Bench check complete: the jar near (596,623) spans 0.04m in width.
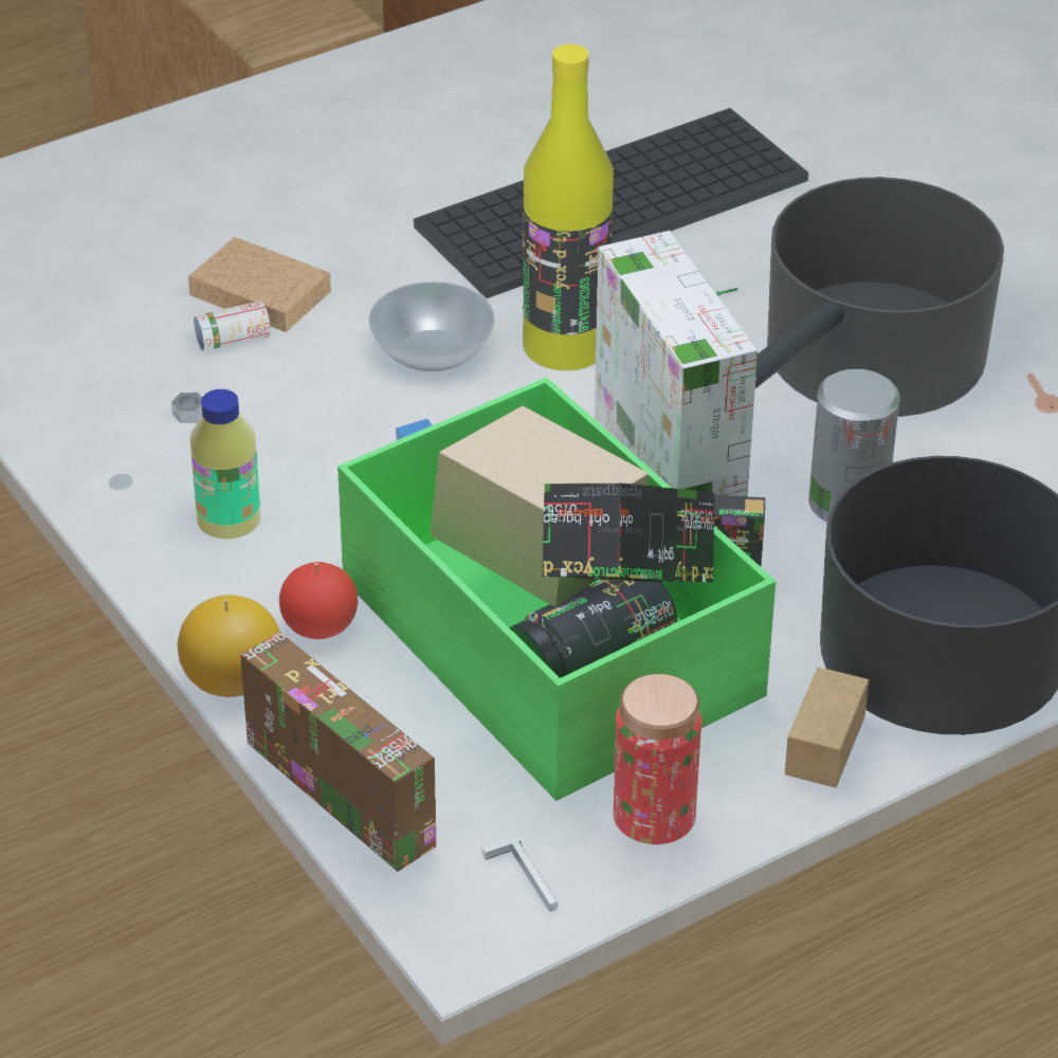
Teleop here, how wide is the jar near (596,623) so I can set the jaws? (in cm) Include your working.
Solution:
True size ≈ 4.0 cm, as given
Answer: 4.0 cm
